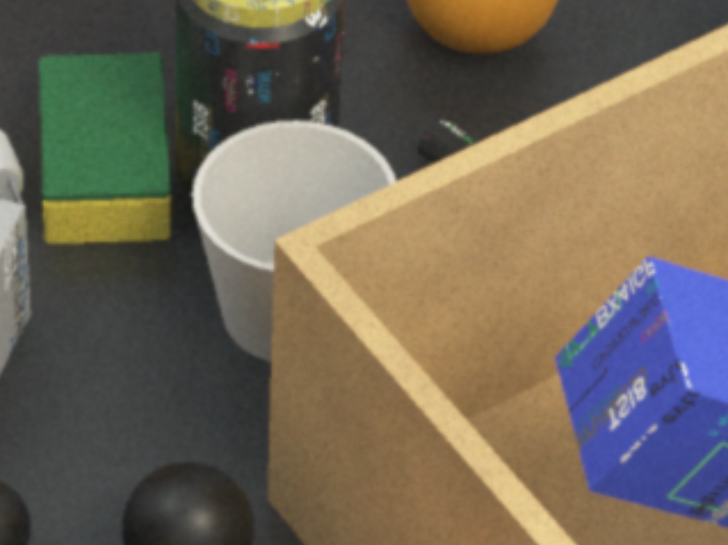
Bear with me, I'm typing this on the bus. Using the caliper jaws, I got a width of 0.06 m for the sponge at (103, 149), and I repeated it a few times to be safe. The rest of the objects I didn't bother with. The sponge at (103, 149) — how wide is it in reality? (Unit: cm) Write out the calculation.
Actual size ≈ 6.0 cm (as stated)
So the width is 6.0 cm.
